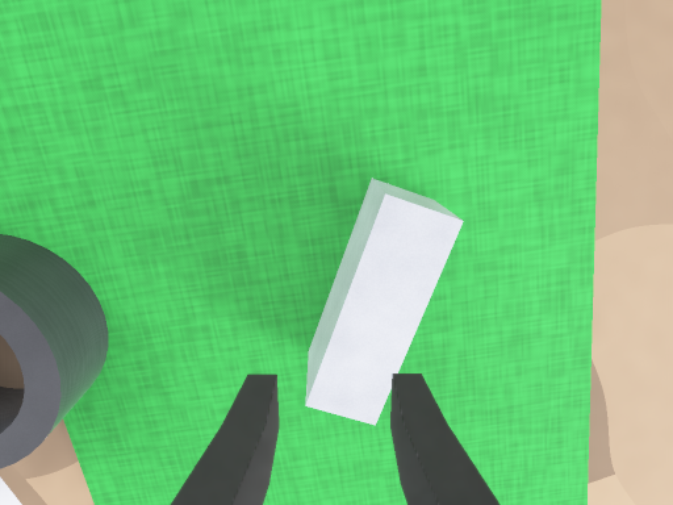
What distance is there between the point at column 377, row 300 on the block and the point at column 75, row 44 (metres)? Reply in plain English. Looks like 0.183 m.
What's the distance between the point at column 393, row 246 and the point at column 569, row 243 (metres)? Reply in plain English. Around 0.118 m, point to point.
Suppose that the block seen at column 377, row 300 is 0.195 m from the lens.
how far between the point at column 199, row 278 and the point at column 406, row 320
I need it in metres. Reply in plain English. I get 0.116 m.
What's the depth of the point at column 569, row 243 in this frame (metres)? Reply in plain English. 0.245 m.
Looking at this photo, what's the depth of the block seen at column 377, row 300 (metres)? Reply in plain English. It's 0.195 m.
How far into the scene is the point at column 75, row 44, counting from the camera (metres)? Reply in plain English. Depth: 0.209 m.
